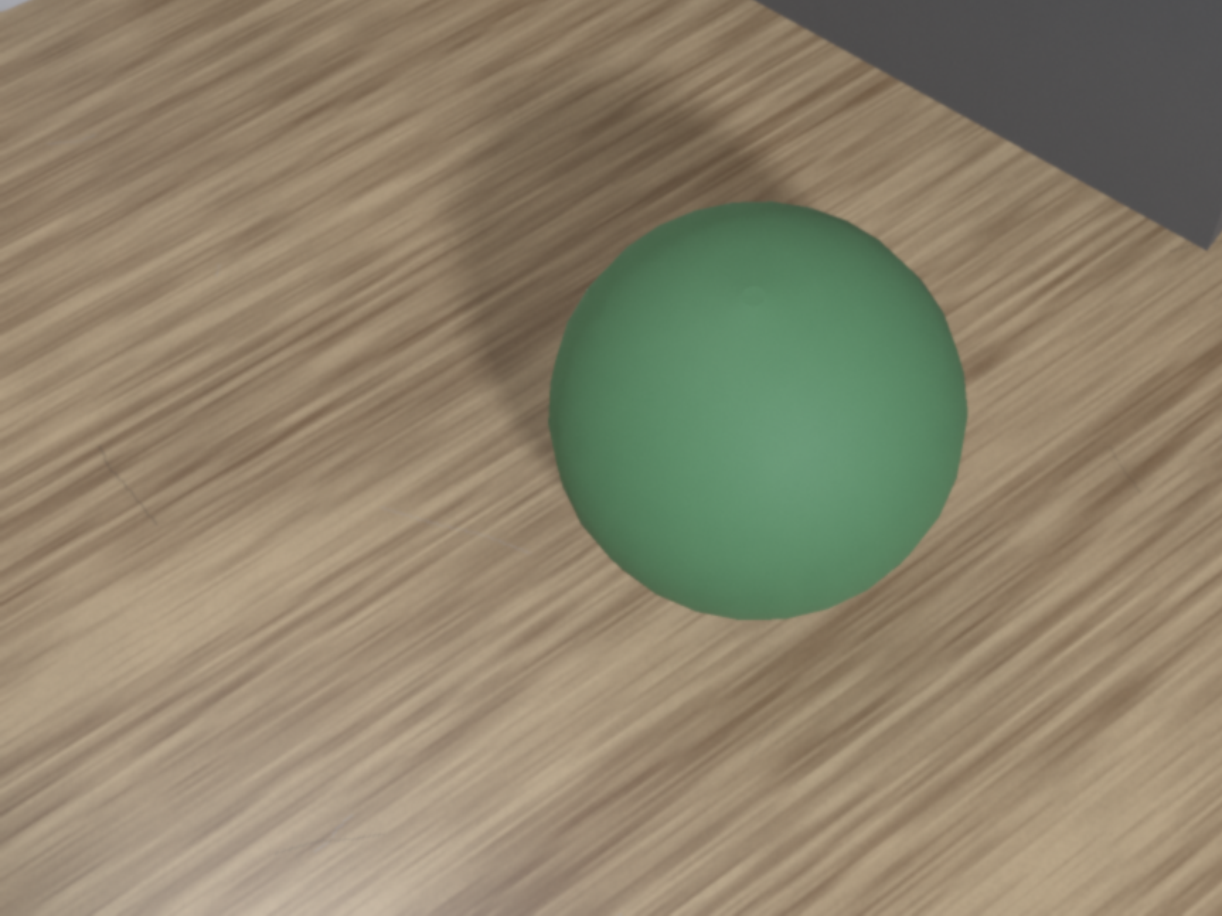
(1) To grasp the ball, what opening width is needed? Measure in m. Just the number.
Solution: 0.054
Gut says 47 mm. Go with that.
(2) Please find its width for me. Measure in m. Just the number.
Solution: 0.054
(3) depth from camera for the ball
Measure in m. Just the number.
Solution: 0.2
